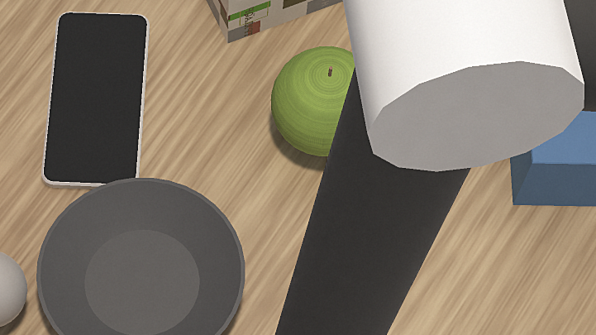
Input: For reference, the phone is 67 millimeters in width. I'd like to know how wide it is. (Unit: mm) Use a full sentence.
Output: The physical width of the phone comes out to 67 millimeters.
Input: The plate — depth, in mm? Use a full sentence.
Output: The plate sits 941 millimeters from the camera.
